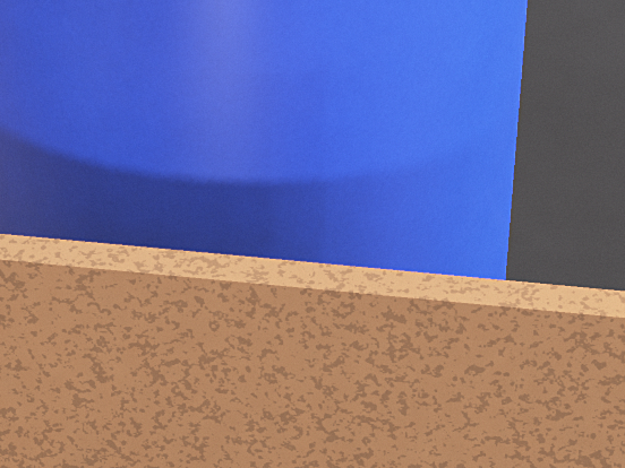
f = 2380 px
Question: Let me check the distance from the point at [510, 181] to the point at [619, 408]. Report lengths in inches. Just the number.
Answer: 2.9

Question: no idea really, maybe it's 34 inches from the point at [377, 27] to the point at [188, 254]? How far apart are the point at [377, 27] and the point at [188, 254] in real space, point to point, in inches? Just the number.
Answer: 1.7

